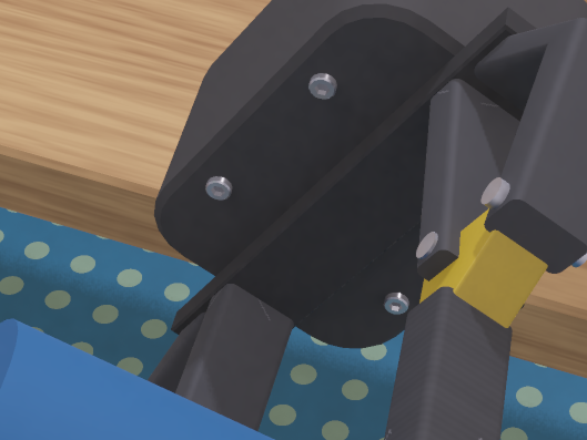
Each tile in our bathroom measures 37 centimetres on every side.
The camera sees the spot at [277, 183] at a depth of 28.7 centimetres.
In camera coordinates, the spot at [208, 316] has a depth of 29.8 centimetres.
